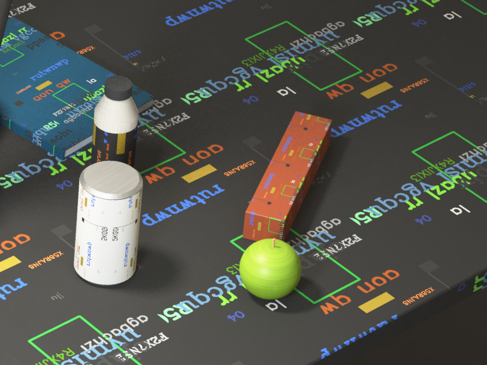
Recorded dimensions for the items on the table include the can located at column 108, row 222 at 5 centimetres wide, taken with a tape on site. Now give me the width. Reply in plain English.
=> 5 centimetres
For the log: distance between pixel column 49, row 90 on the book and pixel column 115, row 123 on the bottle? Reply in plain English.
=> 15 centimetres
